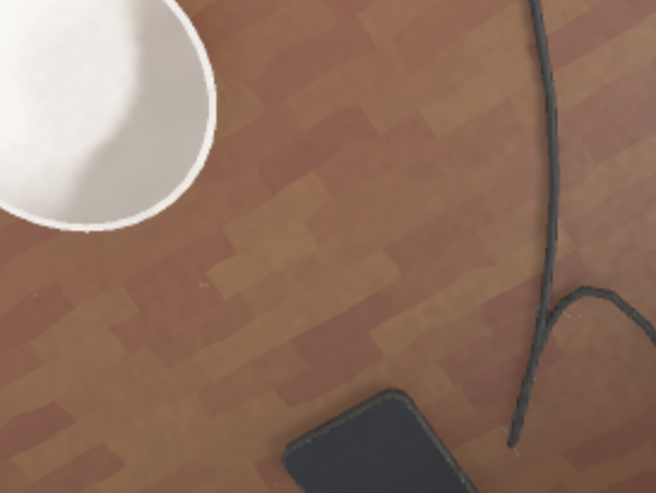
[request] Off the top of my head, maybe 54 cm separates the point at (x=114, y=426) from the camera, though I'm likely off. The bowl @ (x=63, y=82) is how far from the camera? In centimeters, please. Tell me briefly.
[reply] The distance between the lens and the bowl @ (x=63, y=82) is 36.1 cm.
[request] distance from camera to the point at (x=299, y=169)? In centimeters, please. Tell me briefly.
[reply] Along the camera's viewing axis, the point at (x=299, y=169) is 36.6 cm out.
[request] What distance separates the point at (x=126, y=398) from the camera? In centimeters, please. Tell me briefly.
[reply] The range from the camera to the point at (x=126, y=398) is 41.6 cm.
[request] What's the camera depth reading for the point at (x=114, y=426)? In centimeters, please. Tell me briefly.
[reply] The point at (x=114, y=426) is at a depth of 42.2 cm.
